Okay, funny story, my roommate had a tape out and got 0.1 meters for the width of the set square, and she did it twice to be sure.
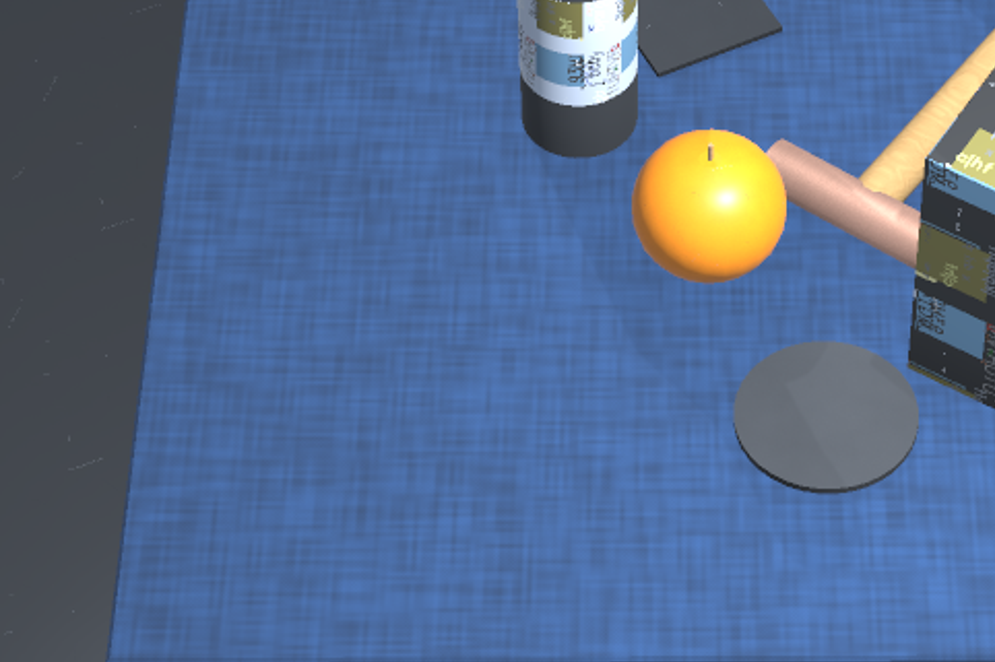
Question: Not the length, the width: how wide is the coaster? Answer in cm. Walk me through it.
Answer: Depth: about 180.6 cm
Edge pixels: (733, 417), (917, 417)
Apparent size = 917 - 733 = 184 px
Focal length: about 3760 px
Actual size = depth * apparent size / focal length = 180.6 * 184 / 3760 = 8.8 cm
